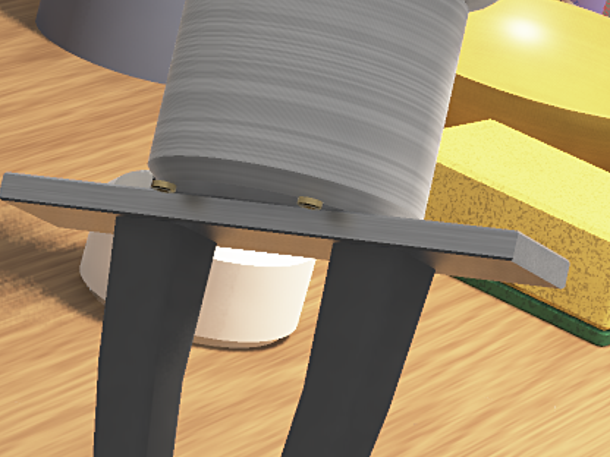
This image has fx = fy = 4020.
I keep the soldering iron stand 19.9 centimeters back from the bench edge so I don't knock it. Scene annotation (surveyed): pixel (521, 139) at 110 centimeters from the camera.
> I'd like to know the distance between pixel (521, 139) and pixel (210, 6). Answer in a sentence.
It comes to 51.7 centimeters.
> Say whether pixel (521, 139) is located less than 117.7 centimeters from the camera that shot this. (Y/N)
Y
